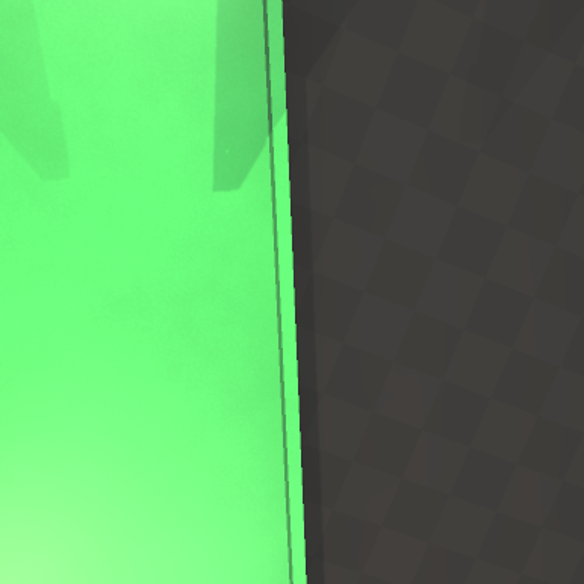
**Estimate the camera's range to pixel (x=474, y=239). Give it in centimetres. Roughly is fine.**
20 centimeters.

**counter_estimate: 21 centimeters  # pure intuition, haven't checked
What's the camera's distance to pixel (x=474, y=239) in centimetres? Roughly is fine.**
20 centimeters.

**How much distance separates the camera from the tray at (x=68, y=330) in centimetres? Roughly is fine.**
18 centimeters.

